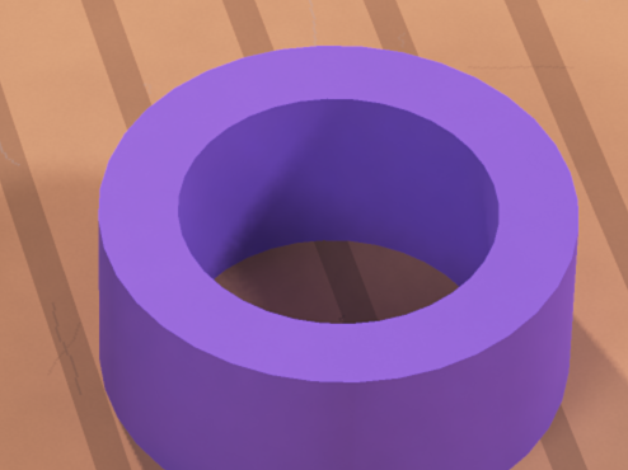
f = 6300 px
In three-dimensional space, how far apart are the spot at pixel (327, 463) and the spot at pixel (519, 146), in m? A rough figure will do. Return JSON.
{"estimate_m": 0.1}

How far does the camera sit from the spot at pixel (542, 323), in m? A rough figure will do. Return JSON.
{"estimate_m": 1.5}

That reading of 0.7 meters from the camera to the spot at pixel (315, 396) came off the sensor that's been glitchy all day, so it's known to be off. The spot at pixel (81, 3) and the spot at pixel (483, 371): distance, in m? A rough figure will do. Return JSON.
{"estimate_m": 0.2}

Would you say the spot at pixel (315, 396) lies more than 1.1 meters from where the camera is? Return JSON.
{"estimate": true}

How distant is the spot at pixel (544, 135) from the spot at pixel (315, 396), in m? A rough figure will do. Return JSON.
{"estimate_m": 0.1}

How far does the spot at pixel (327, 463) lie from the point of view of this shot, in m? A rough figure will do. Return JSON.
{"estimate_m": 1.5}

